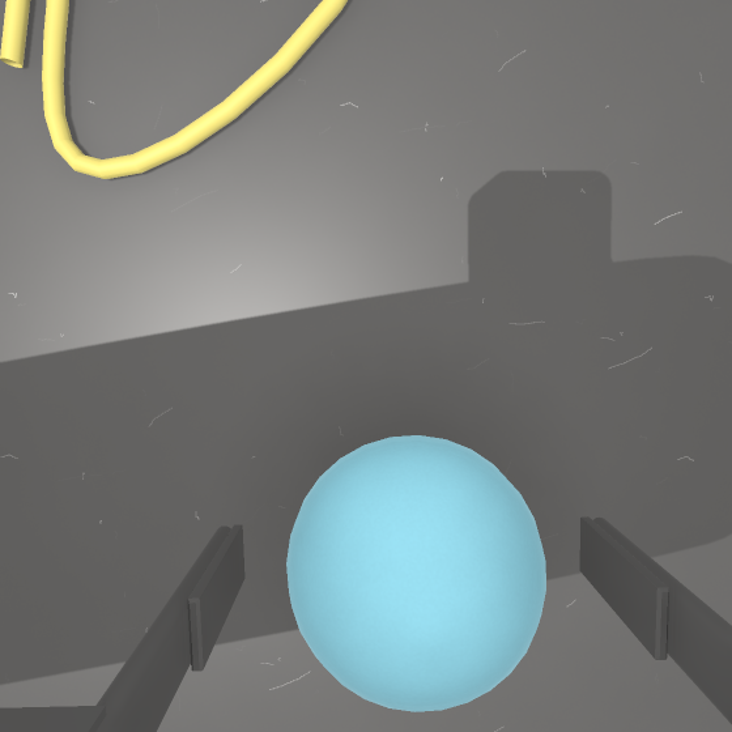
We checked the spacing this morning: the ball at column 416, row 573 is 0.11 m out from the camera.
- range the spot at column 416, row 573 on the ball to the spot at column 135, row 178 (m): 0.147
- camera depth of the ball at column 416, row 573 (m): 0.11
